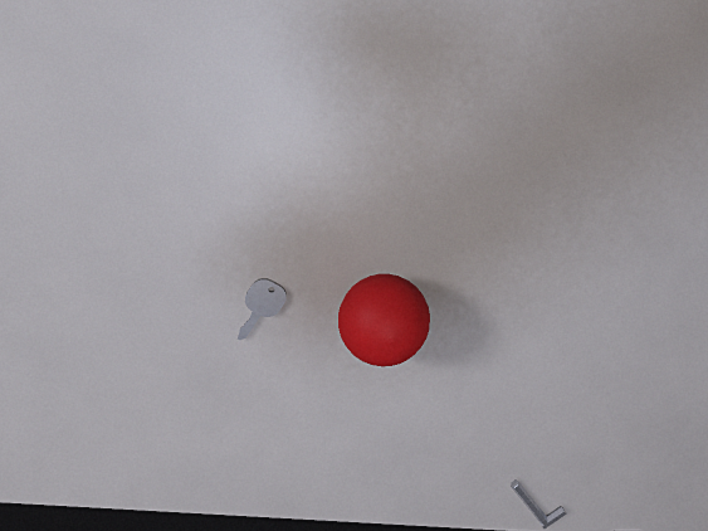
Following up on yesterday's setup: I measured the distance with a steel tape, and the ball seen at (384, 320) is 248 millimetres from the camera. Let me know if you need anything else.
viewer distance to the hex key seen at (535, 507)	341 millimetres.
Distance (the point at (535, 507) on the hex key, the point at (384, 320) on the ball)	189 millimetres.
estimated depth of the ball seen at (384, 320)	248 millimetres.
